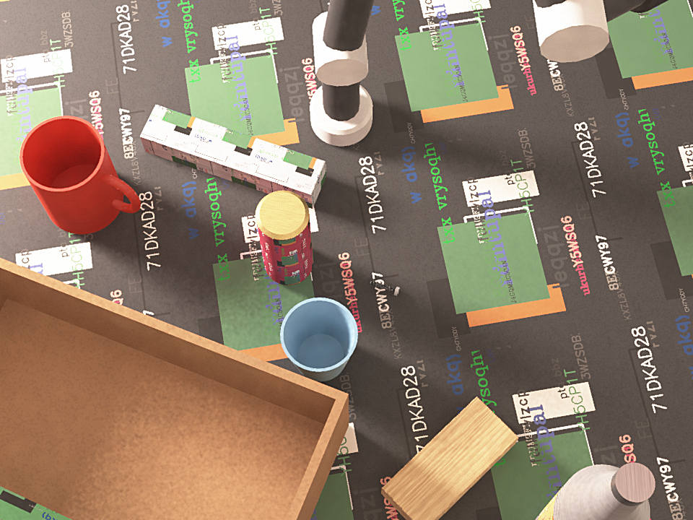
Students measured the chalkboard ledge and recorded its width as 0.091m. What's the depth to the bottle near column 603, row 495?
0.93m, roughly.
